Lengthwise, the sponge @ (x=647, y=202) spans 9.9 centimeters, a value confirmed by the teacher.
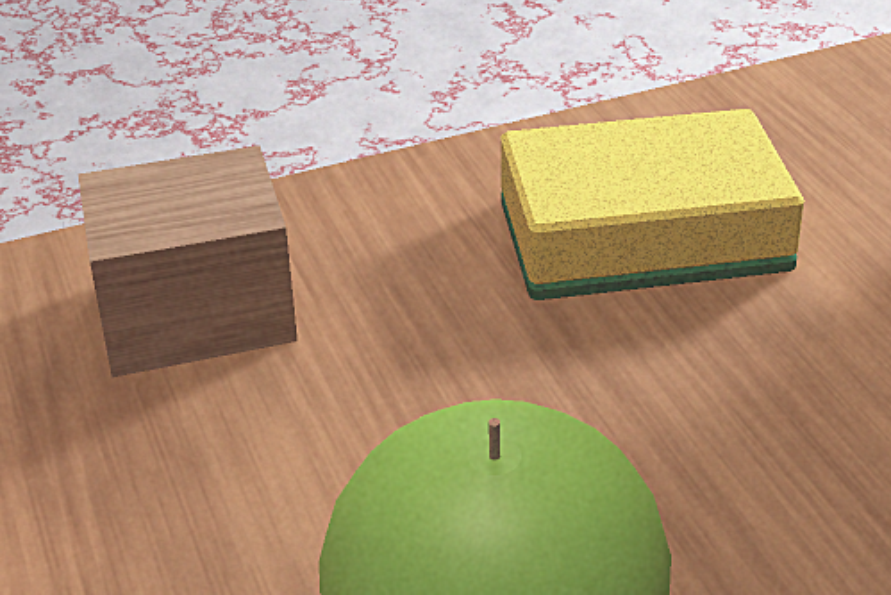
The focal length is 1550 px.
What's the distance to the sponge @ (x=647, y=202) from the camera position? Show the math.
Physical size ≈ 9.9 cm, as given
Endpoints: (505, 217), (796, 188)
Size in the image = √((796 - 505)² + (217 - 188)²) = 292 px
Depth = focal length · physical size / size in the image = 1550 · 9.9 / 292 = 52.6 cm
